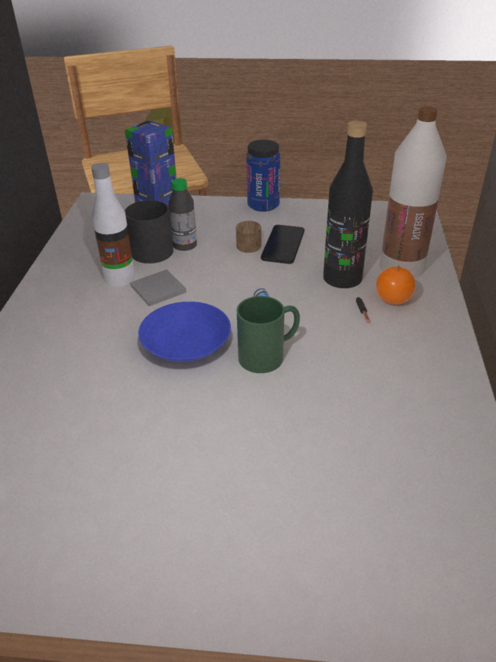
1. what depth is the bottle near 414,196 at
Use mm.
1073 millimeters
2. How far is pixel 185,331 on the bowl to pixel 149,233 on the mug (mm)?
250 millimeters
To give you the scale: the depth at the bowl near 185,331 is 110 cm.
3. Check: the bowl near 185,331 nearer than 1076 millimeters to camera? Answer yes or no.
no
